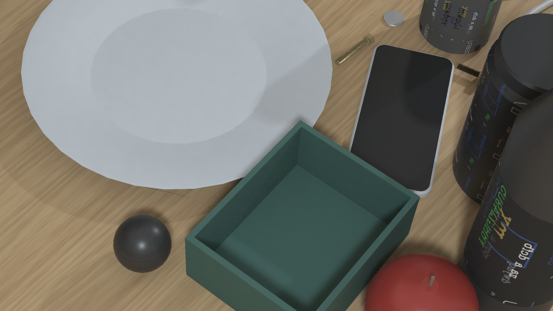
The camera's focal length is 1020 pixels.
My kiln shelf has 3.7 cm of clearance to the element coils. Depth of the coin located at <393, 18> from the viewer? 91.8 cm.
